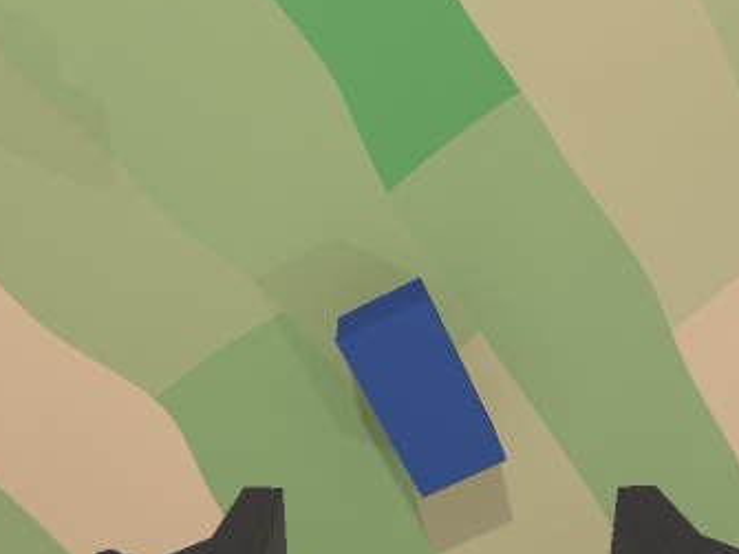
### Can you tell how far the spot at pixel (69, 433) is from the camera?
That's 25.6 cm.

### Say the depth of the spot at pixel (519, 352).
About 25 cm.

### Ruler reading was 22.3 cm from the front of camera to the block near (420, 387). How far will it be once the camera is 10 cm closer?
That would be 12.3 cm.

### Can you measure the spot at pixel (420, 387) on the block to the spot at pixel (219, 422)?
8 cm

